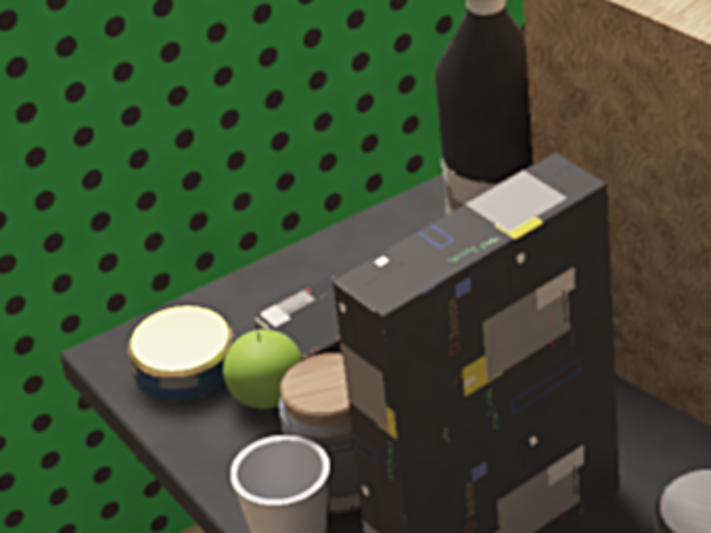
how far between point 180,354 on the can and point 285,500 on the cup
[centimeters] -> 25 centimeters
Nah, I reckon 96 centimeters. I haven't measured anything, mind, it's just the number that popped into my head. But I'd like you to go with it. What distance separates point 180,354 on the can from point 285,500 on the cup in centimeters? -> 25 centimeters
